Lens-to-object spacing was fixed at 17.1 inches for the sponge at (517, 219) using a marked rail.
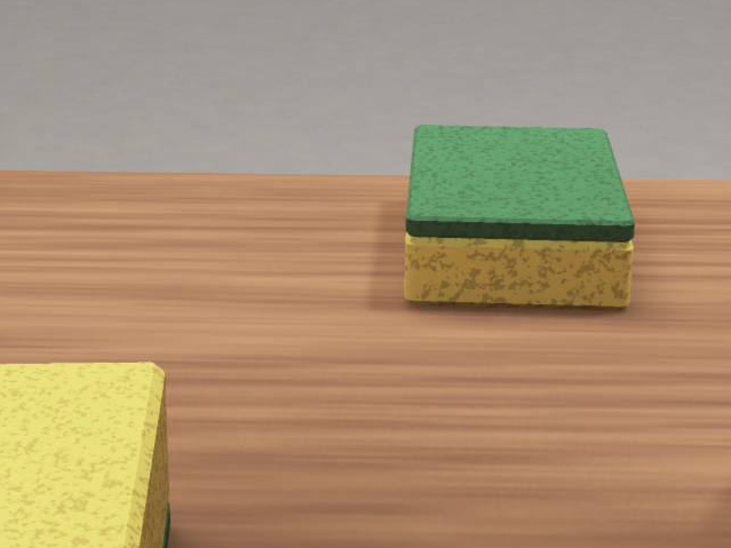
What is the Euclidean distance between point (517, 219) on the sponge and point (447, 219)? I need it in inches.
0.7
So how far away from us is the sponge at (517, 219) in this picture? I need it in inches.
17.1
